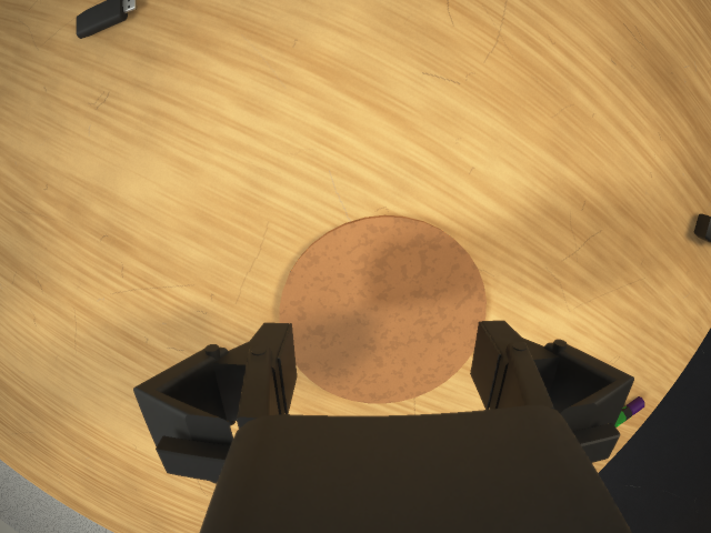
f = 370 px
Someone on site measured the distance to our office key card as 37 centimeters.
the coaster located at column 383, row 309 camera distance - 17.4 centimeters.
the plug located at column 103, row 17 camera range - 11.8 centimeters.
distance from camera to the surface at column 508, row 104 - 14.8 centimeters.
